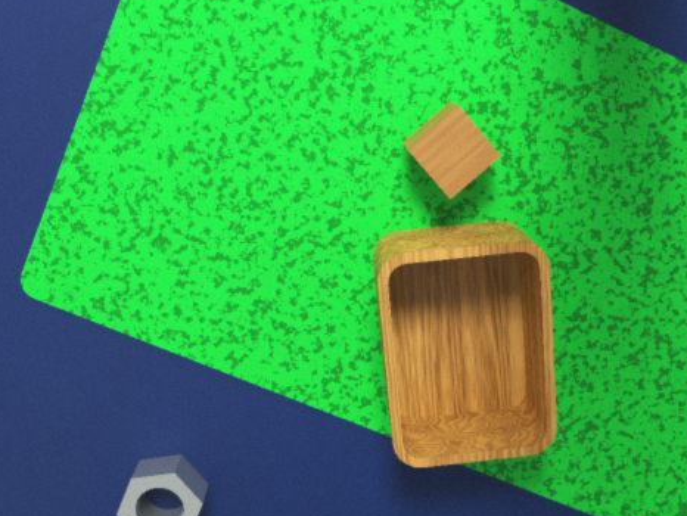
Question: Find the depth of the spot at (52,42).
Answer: 39.1 cm.

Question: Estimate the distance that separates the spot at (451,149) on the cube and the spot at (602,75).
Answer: 8.9 cm.

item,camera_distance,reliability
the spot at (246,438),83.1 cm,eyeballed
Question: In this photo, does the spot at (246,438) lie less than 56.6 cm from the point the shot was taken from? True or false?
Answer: True.

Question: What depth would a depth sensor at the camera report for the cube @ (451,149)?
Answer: 37.3 cm.

